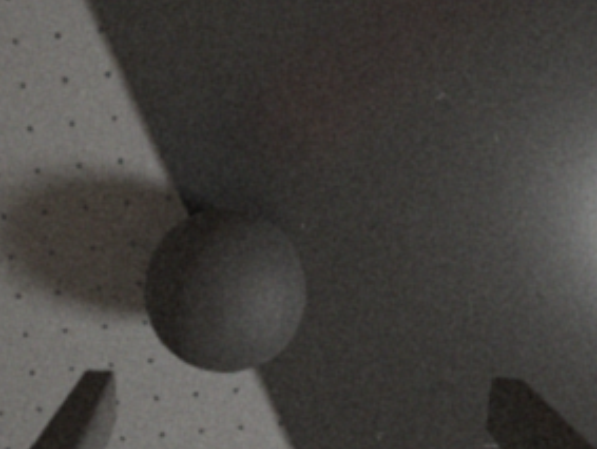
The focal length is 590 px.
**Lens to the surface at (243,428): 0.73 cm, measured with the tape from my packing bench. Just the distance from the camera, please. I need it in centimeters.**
It looks closer to 32.1 cm, so I'd double-check that 0.73 cm.

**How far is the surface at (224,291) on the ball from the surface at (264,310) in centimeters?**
roughly 1.8 cm

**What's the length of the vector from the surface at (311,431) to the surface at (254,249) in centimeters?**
approx 13.2 cm

